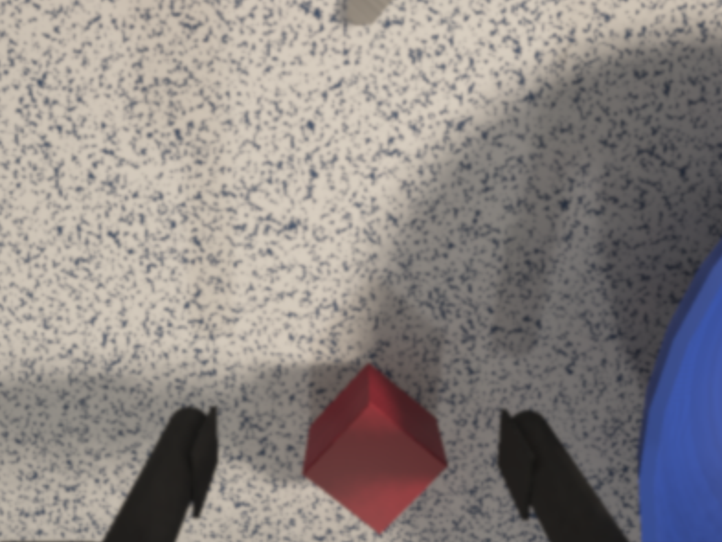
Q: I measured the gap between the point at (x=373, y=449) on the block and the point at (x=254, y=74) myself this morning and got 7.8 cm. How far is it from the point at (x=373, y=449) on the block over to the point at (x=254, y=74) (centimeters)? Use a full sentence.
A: Measured point to point, the point at (x=373, y=449) on the block and the point at (x=254, y=74) are 7.8 cm apart.
